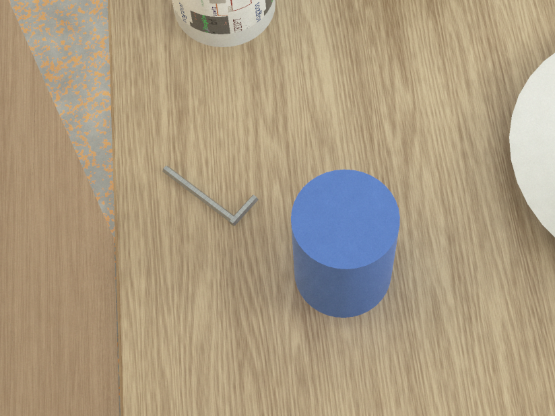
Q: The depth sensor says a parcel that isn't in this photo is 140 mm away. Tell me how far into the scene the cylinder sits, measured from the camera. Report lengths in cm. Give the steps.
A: Real span ≈ 5.3 cm
Endpoints: (292, 243), (396, 243)
Span in pixels = 396 - 292 = 104 px
Focal length ≈ 1080 px
Distance from the camera = focal length · real span / span in pixels = 1080 · 5.3 / 104 = 55.0 cm
